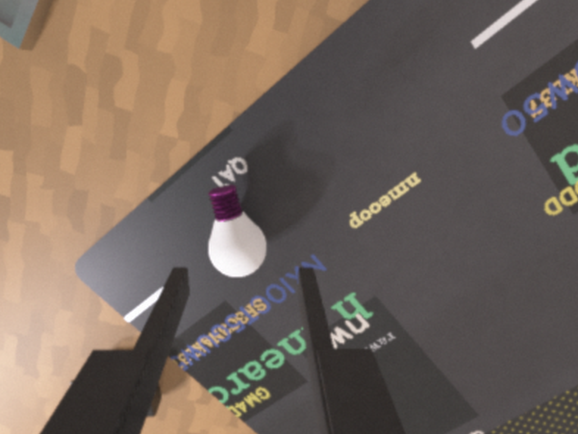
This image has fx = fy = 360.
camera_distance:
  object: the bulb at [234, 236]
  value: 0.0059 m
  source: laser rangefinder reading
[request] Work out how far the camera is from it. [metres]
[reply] It looks closer to 0.199 m, so I'd double-check that 0.0059 m.
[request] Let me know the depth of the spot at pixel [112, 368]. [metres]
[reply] 0.103 m
